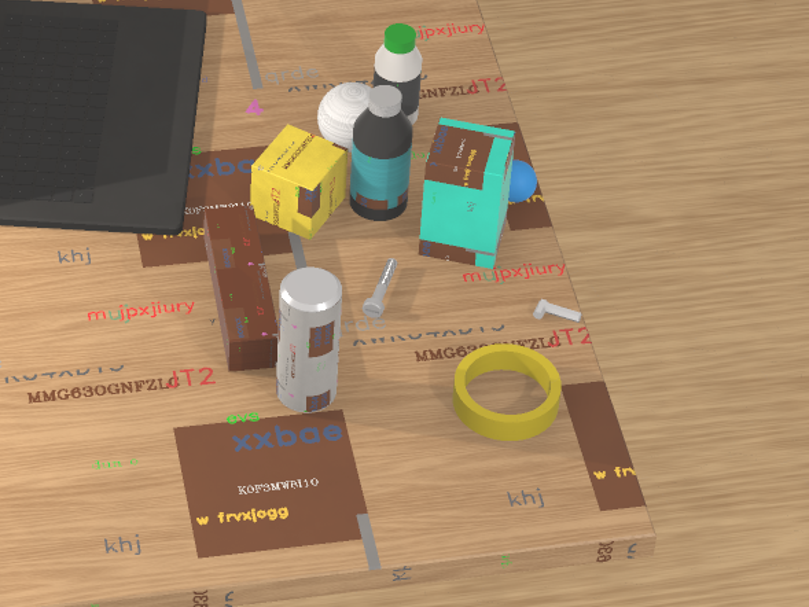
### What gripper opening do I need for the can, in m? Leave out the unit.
0.05

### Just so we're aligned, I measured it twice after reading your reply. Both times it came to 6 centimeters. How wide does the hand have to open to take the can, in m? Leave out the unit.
0.06

